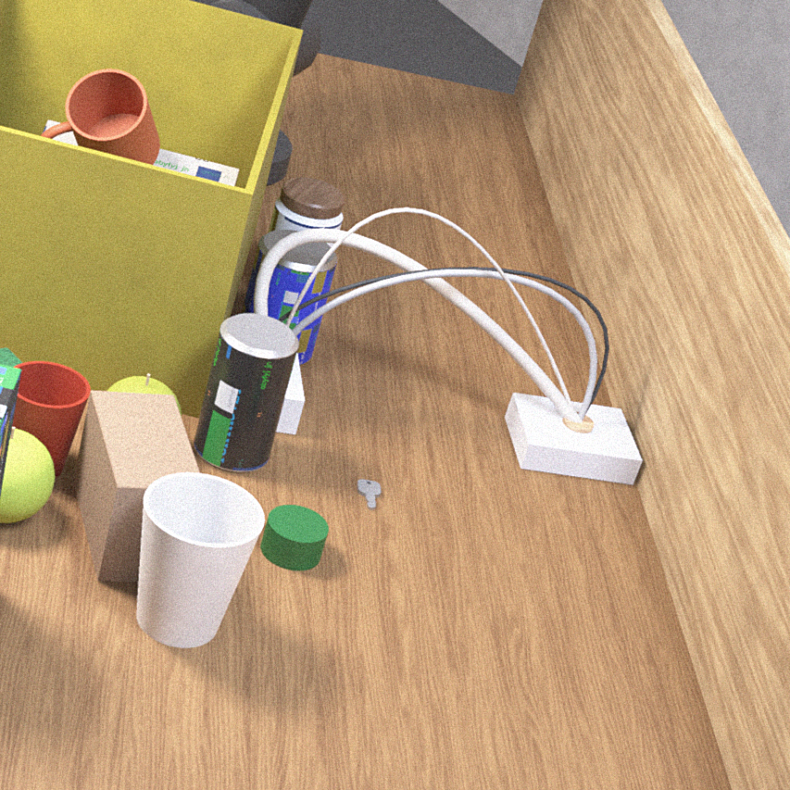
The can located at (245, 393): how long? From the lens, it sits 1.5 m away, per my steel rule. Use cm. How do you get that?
Depth = 150.0 cm, as given
Edges: (225, 471), (264, 316)
Size in pixels = sqrt((264 - 225)^2 + (471 - 316)^2) = 160 px
Focal length: about 1820 px
True size = depth * size in pixels / focal length = 150.0 * 160 / 1820 = 13.2 cm
